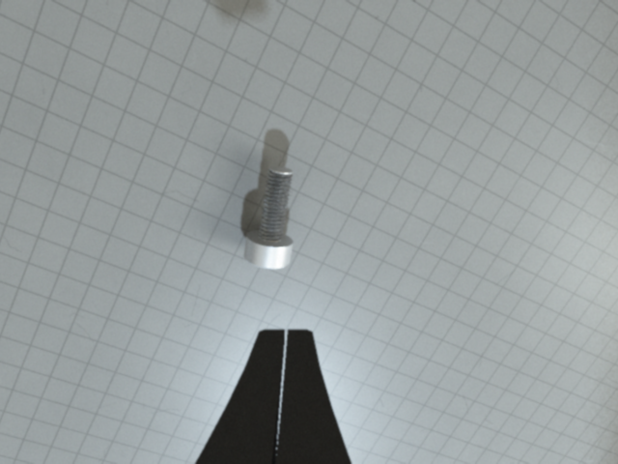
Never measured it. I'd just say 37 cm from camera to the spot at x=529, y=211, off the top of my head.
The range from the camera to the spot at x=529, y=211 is 23 cm.
